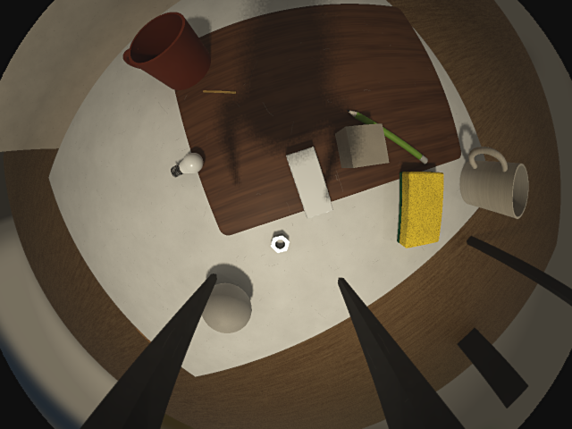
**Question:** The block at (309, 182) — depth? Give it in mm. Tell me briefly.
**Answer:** About 204 mm.

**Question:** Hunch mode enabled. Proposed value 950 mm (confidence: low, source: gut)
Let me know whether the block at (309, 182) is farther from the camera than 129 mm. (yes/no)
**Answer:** yes

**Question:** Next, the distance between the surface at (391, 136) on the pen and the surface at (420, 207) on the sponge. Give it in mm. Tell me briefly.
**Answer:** Looks like 96 mm.

